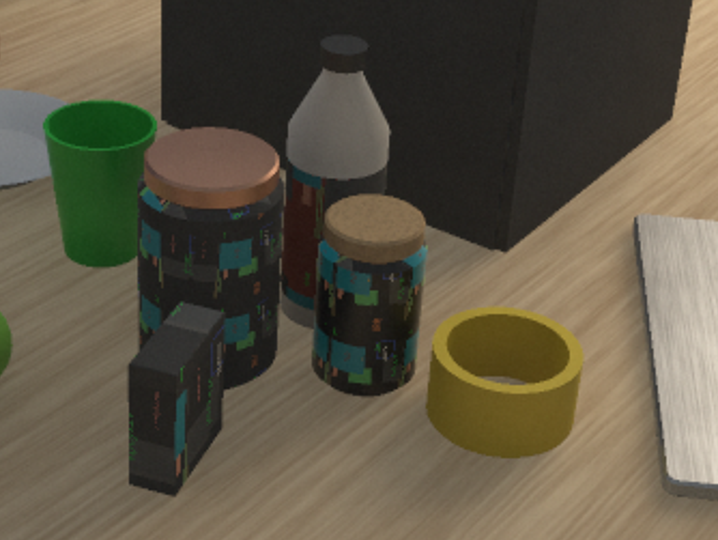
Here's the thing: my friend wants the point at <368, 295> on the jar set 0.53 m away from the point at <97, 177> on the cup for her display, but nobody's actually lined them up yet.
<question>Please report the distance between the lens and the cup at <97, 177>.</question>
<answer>1.079 m</answer>
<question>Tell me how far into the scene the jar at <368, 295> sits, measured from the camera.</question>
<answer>0.971 m</answer>
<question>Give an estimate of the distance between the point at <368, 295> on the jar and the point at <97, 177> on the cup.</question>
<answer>0.224 m</answer>
